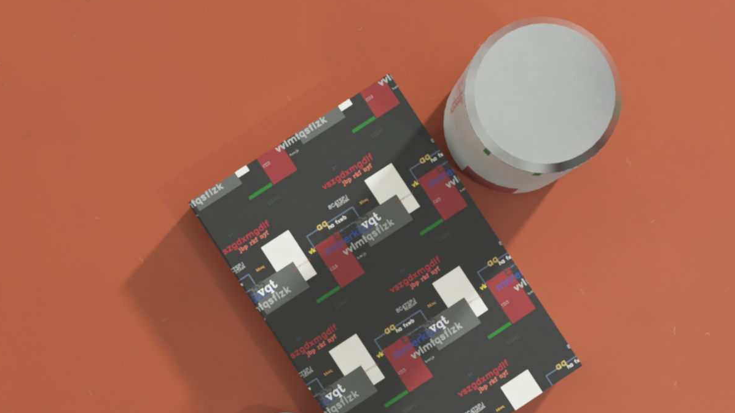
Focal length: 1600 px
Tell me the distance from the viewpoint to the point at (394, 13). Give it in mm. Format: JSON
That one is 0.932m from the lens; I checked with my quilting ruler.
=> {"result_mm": 932}
